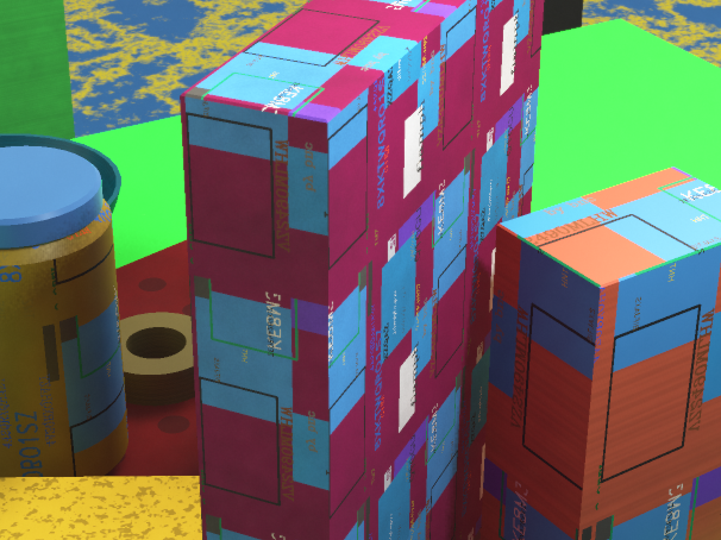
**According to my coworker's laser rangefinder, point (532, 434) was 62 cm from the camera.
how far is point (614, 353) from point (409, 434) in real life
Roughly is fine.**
Straight line: 8 cm.

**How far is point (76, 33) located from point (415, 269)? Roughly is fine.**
It comes to 225 cm.

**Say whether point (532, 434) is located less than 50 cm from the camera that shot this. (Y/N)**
N

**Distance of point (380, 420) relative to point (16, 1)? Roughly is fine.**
It comes to 144 cm.

